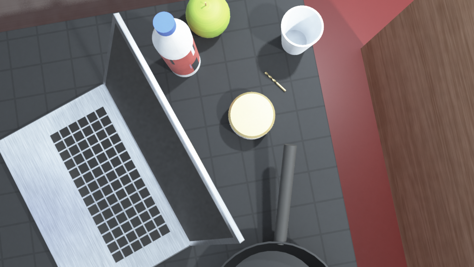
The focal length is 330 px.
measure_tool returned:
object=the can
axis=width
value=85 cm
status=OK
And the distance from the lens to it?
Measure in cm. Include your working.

85 cm can't be right, so I'll go by the picture.
Actual size ≈ 8.5 cm
Edge pixels: (234, 132), (268, 98)
Apparent size = √((268 − 234)² + (132 − 98)²) = 48 px
Depth = focal length × actual size ÷ apparent size = 330 × 8.5 ÷ 48 = 58.4 cm
